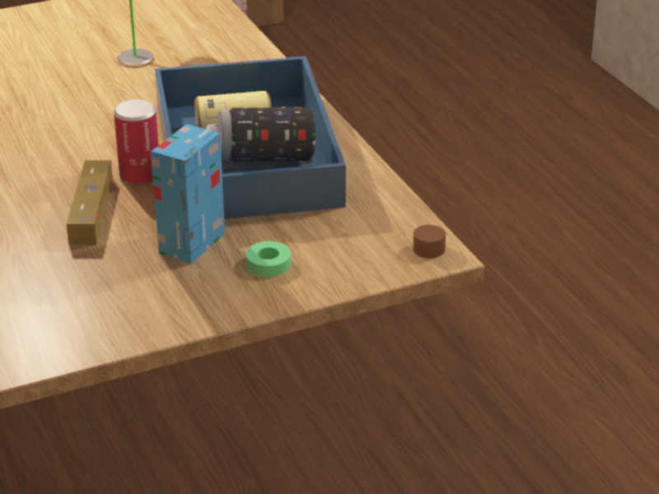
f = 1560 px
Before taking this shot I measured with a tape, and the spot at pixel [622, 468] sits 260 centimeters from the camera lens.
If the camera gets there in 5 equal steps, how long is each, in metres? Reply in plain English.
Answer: That would be 0.52 meters.
